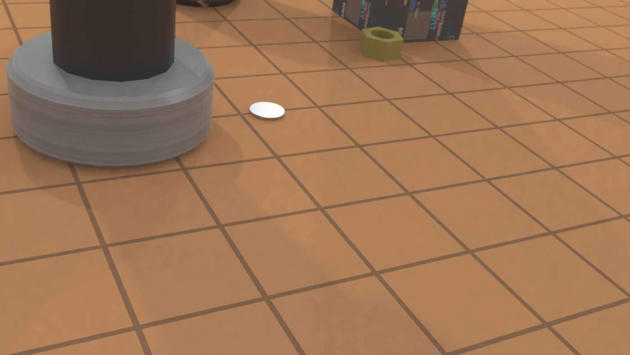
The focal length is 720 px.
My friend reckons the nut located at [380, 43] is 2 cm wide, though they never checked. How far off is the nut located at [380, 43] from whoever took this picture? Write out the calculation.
Actual size ≈ 2.8 cm
Opposite edges: (360, 40), (401, 48)
Size in the image = √((401 - 360)² + (48 - 40)²) = 42 px
Depth = focal length × actual size / size in the image = 720 × 2.8 / 42 = 48.0 cm
